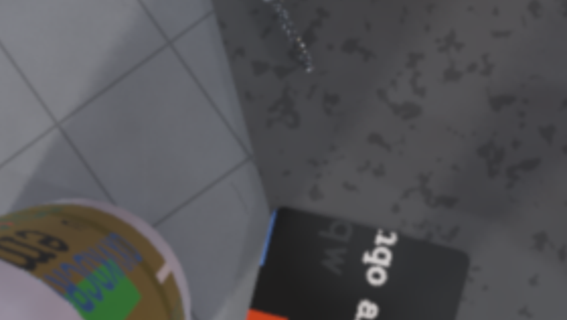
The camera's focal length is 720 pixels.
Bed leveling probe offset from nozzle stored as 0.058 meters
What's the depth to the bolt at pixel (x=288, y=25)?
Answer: Roughly 0.19 meters from the viewpoint.
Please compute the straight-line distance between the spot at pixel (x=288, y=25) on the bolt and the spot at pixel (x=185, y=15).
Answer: About 0.028 meters apart.
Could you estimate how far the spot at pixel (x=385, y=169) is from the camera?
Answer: Around 0.195 meters.
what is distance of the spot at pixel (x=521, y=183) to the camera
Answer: 0.197 meters from the camera.
